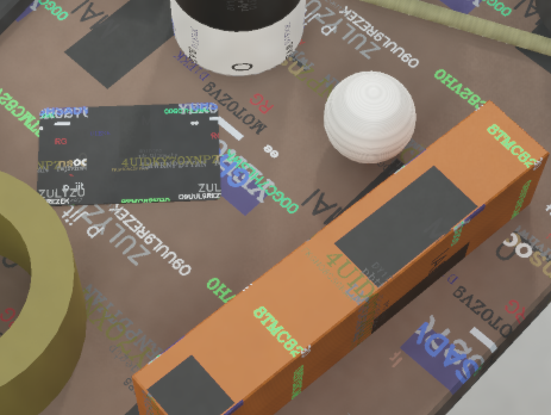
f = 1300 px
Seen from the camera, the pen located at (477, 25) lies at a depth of 25.6 inches.
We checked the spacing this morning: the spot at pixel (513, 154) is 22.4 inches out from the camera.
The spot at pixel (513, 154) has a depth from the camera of 22.4 inches.
